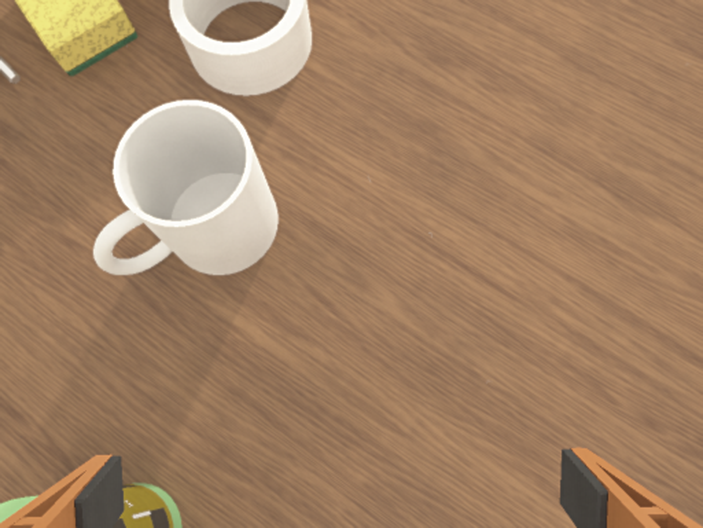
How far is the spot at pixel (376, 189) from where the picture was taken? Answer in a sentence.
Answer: The depth is 42 cm.
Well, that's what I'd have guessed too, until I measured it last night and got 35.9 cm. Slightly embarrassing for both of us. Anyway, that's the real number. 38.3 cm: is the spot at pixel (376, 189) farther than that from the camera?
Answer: no
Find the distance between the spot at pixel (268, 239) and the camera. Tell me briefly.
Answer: 34.3 cm.
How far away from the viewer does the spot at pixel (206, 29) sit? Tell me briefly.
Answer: Depth: 39.9 cm.
